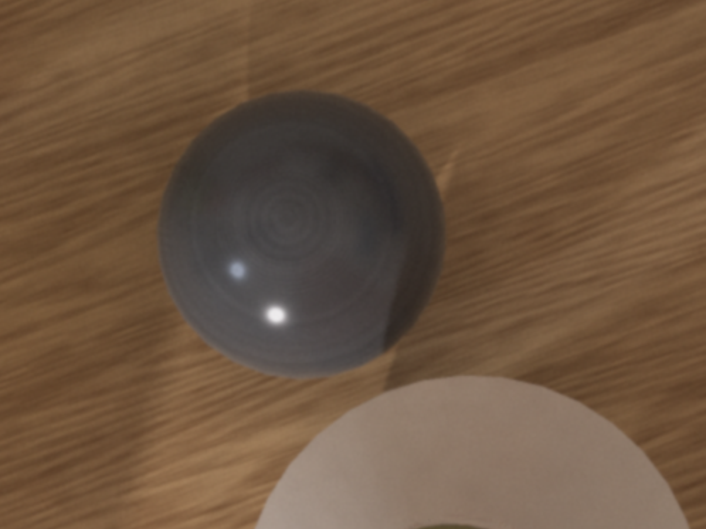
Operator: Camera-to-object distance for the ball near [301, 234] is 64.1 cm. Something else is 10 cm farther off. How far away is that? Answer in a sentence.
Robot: That comes to 74.1 cm.
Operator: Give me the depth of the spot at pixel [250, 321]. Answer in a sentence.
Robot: The range from the camera to the spot at pixel [250, 321] is 65.1 cm.
